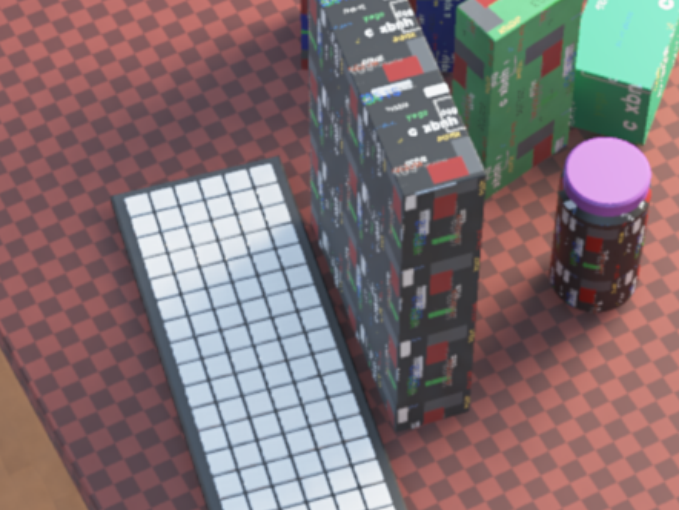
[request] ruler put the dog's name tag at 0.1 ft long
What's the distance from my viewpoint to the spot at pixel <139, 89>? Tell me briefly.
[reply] About 7 ft.
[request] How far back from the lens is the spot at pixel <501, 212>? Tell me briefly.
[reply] Roughly 6.8 ft from the viewpoint.
